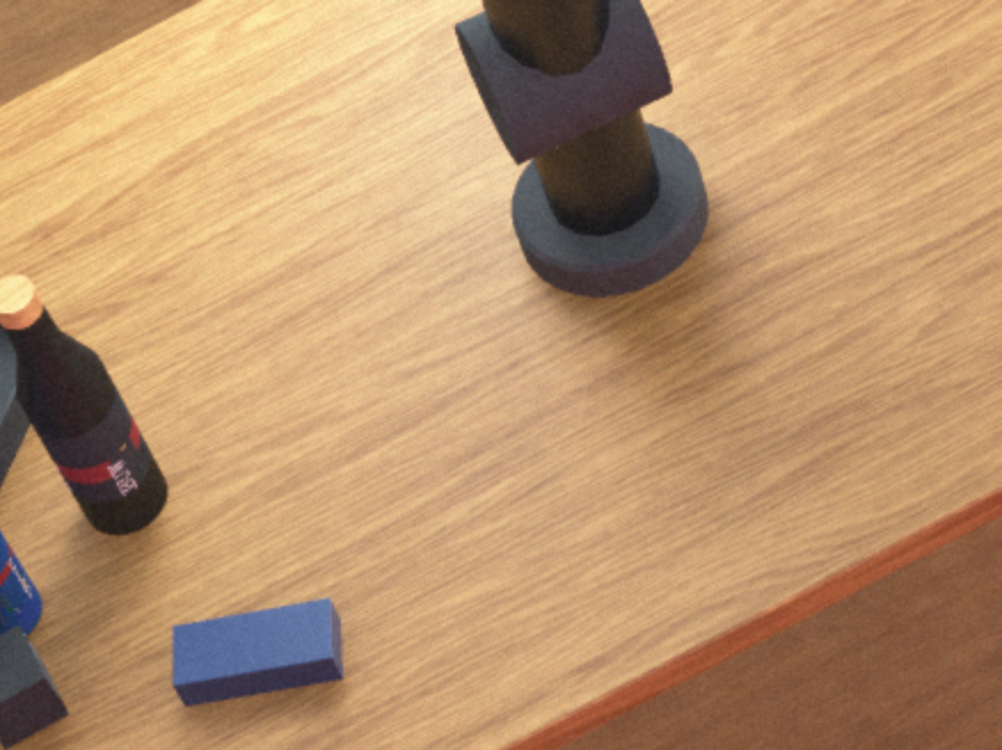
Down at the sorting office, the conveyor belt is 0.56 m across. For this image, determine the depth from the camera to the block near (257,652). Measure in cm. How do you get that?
True size ≈ 5.0 cm
Edge pixels: (250, 614), (263, 690)
Apparent size = √((263 − 250)² + (690 − 614)²) = 77 px
Focal length ≈ 3340 px
Depth = focal length × true size ÷ apparent size = 3340 × 5.0 ÷ 77 = 216.9 cm
